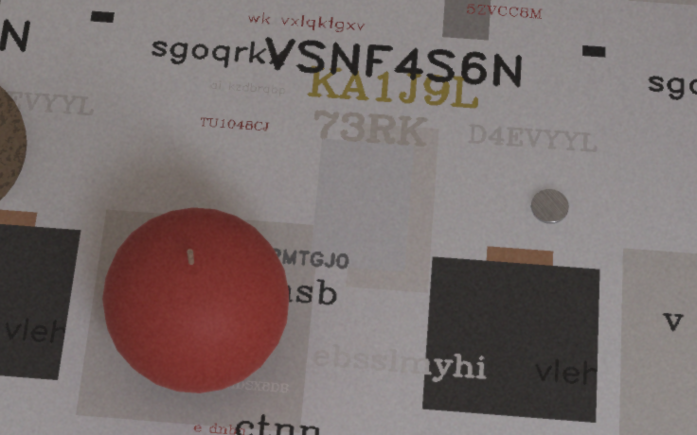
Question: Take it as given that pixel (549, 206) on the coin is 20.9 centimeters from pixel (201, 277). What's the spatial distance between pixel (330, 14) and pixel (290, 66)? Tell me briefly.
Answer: It comes to 4 centimeters.

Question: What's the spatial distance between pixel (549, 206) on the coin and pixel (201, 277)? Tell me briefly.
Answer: Straight line: 20.9 centimeters.

